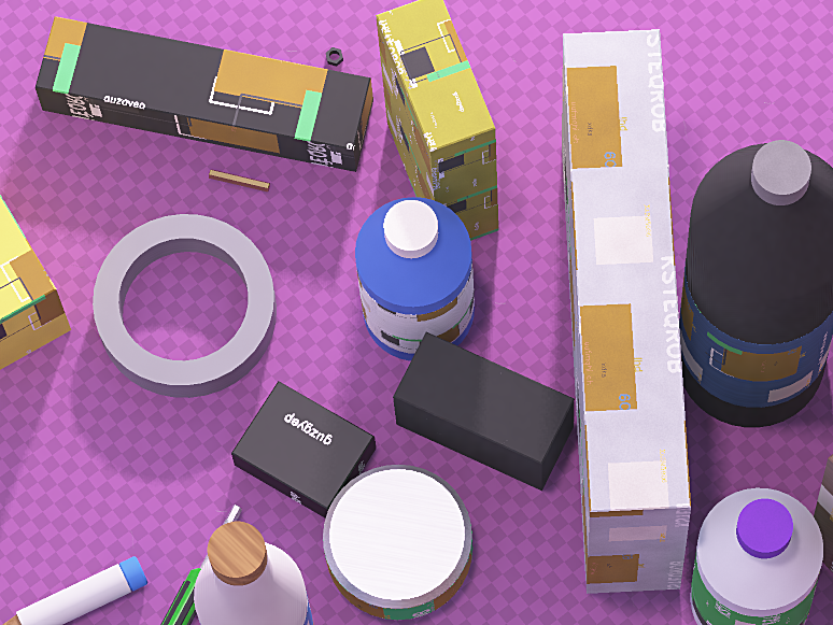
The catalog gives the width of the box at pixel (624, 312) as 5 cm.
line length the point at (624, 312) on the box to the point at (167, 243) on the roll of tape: 28 cm
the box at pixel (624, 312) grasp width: 5 cm
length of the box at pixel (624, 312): 28 cm
